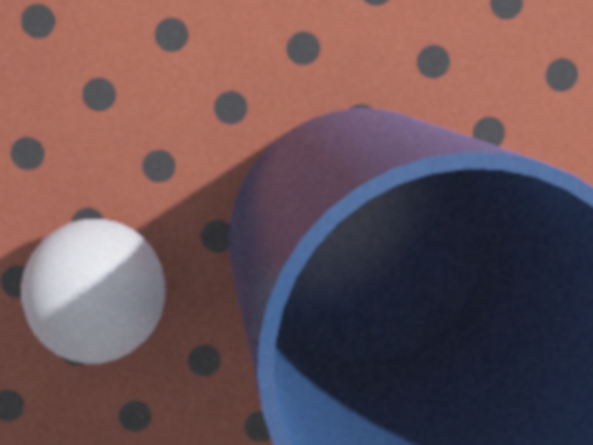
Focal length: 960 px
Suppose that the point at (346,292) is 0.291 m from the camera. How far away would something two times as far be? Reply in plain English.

That comes to 0.582 m.

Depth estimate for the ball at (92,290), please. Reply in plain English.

0.246 m from the camera.

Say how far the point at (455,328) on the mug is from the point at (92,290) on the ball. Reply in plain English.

I get 0.11 m.

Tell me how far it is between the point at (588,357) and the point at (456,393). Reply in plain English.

It comes to 0.048 m.

